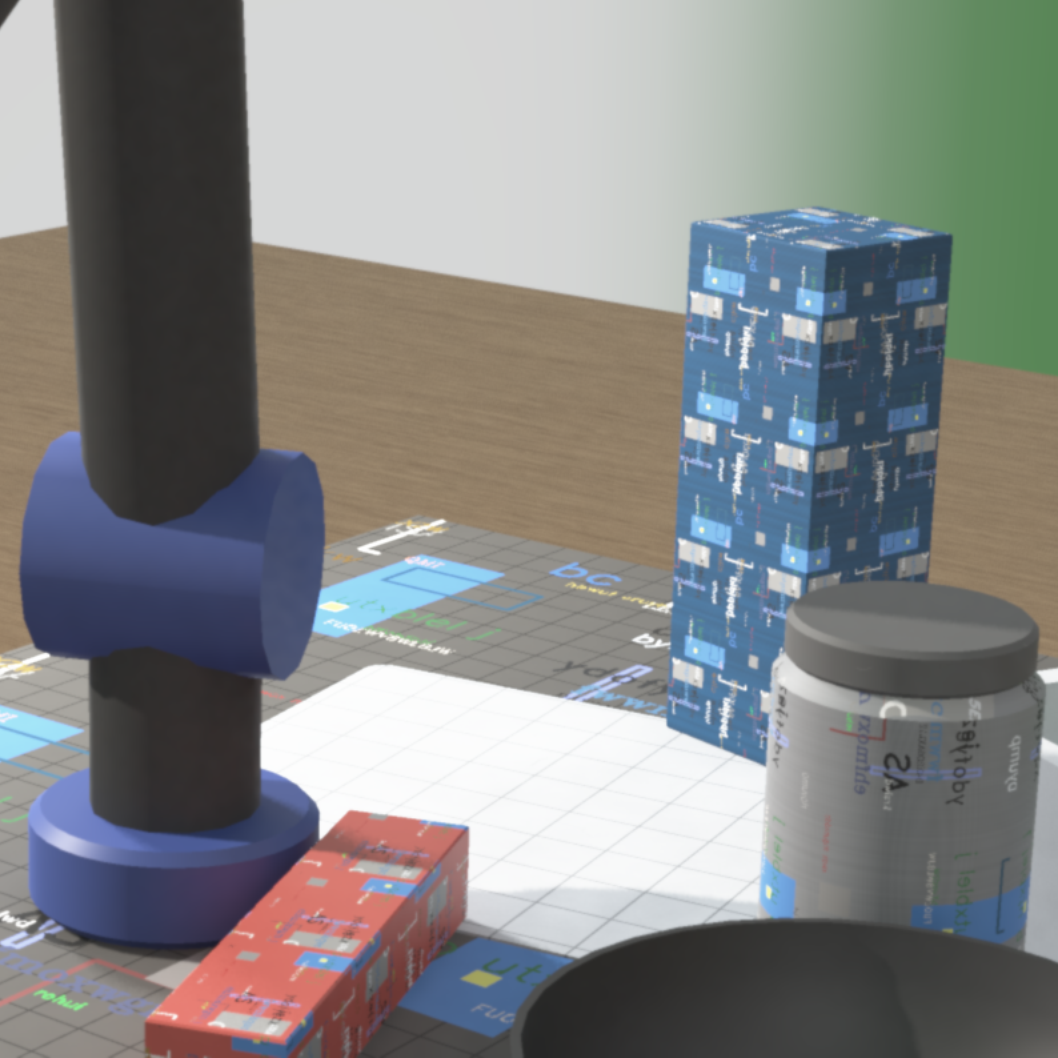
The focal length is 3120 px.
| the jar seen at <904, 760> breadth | 8.2 centimeters. |
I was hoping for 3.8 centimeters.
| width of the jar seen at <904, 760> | 8.2 centimeters. |
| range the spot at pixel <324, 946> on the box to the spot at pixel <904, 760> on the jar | 18.9 centimeters. |
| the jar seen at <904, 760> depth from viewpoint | 92.7 centimeters. |
